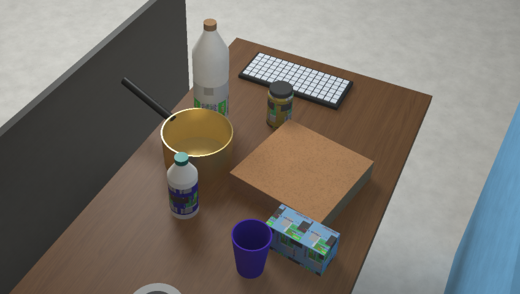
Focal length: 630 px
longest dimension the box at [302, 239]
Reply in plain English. 0.16 meters, roughly.
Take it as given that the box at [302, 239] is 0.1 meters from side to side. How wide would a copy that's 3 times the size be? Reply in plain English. It works out to 0.3 meters.
